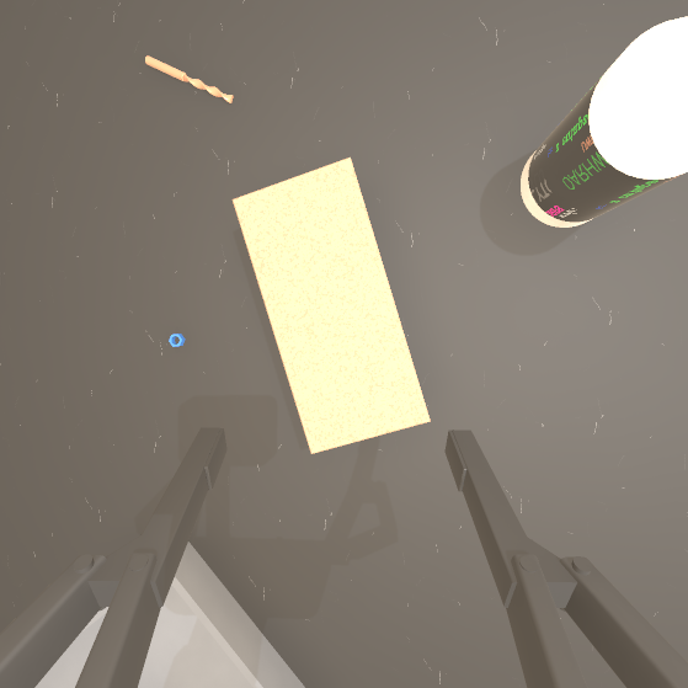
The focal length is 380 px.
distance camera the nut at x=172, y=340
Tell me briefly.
Depth: 302 mm.
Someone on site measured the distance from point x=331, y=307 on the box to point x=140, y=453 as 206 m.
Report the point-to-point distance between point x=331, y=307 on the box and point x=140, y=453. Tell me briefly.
I think there's been a mix-up: it looks like 206 mm, not 206 m.
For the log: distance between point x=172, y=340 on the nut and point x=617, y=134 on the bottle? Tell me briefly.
About 301 mm apart.
